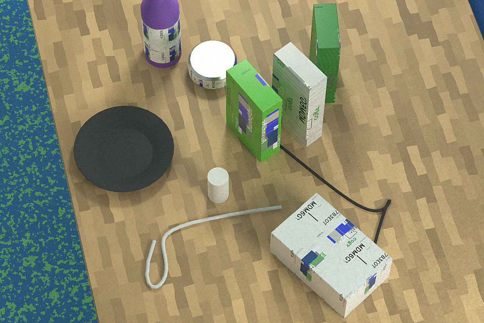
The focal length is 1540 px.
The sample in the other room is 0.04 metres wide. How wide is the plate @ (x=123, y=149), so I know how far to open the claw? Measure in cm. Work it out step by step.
Distance from the camera ≈ 258.8 cm
Endpoints: (73, 154), (173, 143)
Size in the image = √((173 − 73)² + (154 − 143)²) = 101 px
True size = distance from the camera × size in the image ÷ focal length = 258.8 × 101 ÷ 1540 = 17.0 cm
